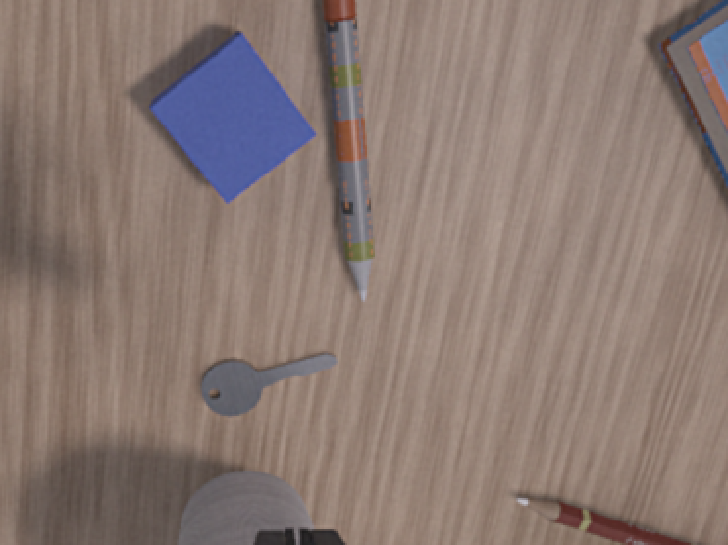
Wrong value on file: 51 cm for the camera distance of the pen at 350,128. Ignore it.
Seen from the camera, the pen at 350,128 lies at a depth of 24.3 cm.
